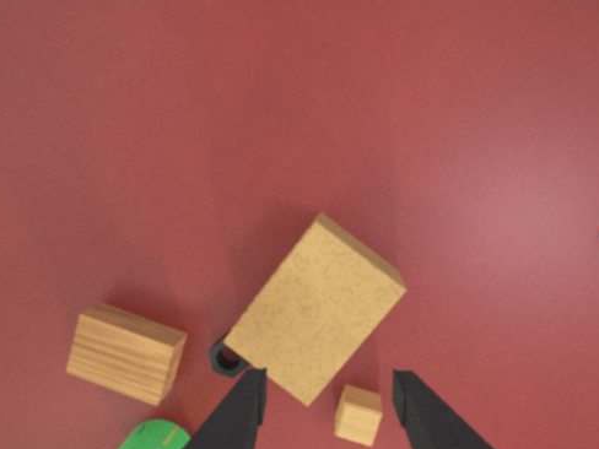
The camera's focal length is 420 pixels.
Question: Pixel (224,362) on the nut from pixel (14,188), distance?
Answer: 195 millimetres.

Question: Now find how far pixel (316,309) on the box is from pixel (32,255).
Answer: 217 millimetres.

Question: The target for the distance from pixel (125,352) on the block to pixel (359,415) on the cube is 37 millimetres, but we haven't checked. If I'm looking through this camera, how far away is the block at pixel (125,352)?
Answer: 287 millimetres.

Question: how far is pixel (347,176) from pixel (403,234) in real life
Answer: 53 millimetres.

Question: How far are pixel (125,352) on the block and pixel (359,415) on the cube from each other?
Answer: 161 millimetres.

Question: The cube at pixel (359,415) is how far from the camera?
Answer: 273 millimetres.

